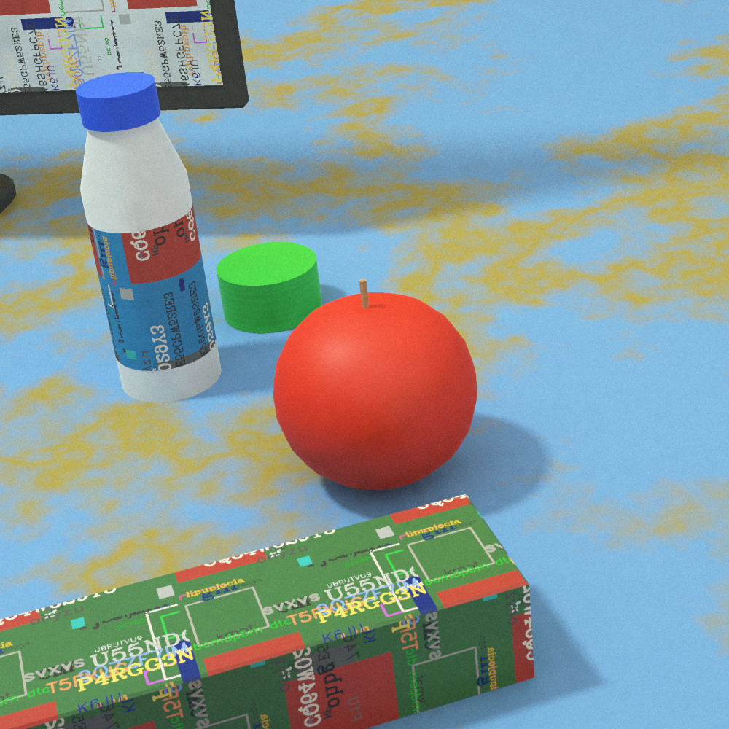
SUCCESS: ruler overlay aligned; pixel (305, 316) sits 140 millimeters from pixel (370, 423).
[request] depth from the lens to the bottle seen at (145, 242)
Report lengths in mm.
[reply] Approx. 468 millimeters
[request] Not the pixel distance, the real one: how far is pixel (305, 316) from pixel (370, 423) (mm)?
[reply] 140 millimeters
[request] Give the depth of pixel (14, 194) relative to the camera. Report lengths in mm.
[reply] Approx. 680 millimeters
